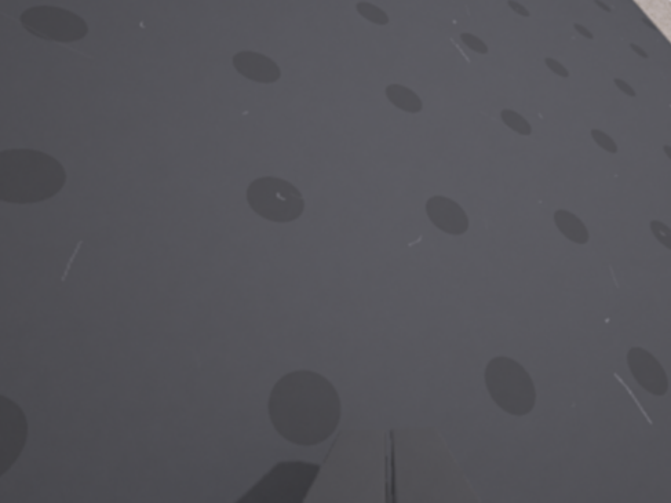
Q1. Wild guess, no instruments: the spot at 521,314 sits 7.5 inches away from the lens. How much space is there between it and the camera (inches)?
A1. I'd estimate 5.5 inches.

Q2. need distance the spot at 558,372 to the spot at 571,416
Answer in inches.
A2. 0.4 inches or so.

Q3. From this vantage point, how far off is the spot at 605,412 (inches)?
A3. 5.1 inches from the camera.

